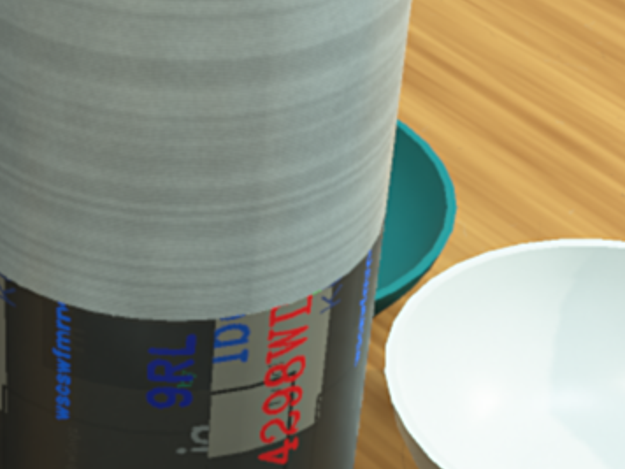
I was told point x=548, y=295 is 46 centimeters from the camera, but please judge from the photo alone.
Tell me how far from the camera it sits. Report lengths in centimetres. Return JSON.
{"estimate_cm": 58.7}
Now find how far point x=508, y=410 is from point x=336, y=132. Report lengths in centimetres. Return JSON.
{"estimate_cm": 24.6}
